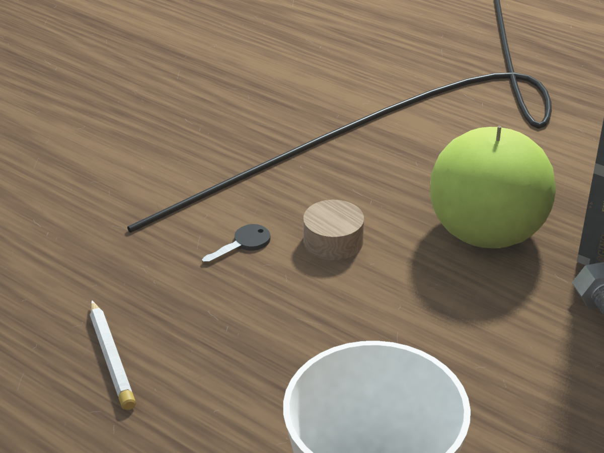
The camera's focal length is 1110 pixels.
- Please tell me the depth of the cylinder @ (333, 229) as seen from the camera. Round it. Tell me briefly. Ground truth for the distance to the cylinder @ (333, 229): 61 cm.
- The depth is 61 cm.
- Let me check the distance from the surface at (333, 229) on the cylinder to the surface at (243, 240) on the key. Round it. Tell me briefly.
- Straight line: 5 cm.
